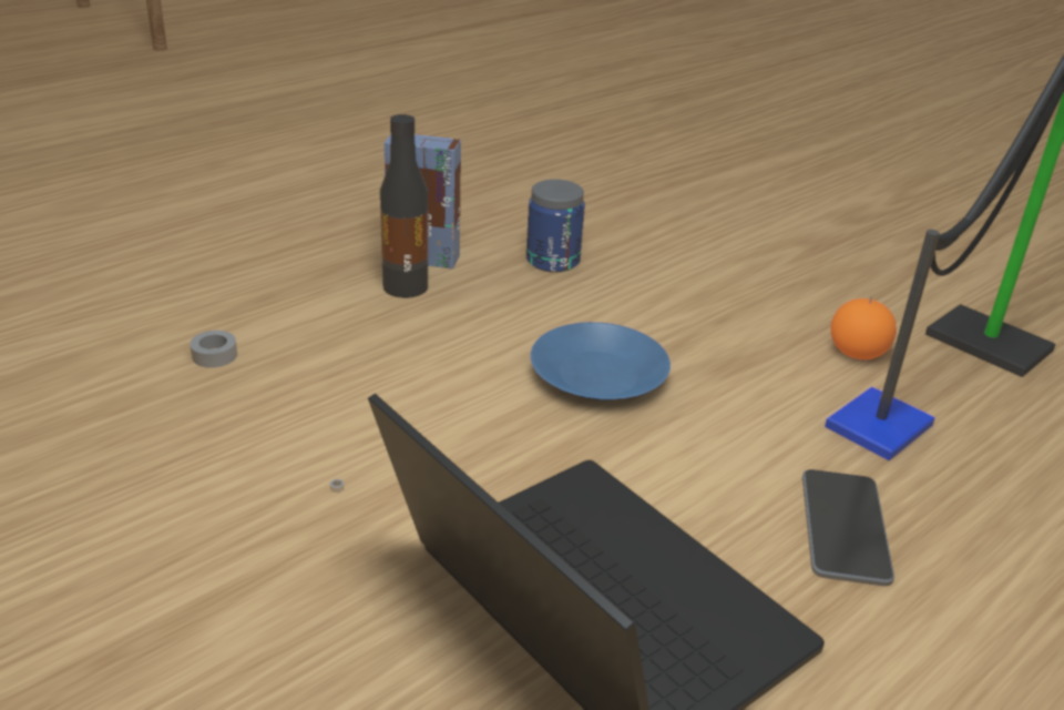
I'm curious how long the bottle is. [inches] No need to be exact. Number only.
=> 9
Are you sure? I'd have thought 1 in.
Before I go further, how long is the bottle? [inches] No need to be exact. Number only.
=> 9
